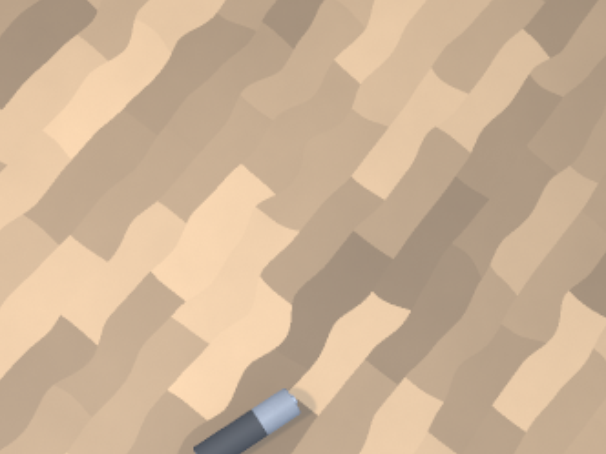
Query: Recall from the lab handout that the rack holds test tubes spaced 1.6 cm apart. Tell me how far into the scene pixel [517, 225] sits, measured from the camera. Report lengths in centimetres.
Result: The camera sees pixel [517, 225] at a depth of 43 cm.
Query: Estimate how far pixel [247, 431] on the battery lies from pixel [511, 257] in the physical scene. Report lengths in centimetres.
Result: Going straight from pixel [247, 431] on the battery to pixel [511, 257] covers 15.7 cm.
